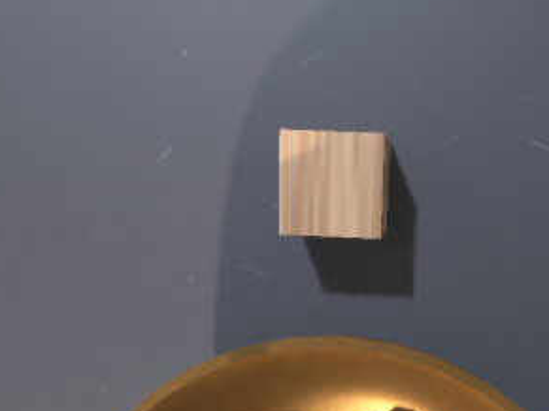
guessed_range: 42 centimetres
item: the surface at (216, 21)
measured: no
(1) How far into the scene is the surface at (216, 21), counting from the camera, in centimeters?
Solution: The camera is separated from the surface at (216, 21) by 22.2 centimetres.
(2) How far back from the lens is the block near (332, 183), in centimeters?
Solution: Relative to the camera, the block near (332, 183) sits at a depth of 18.6 centimetres.
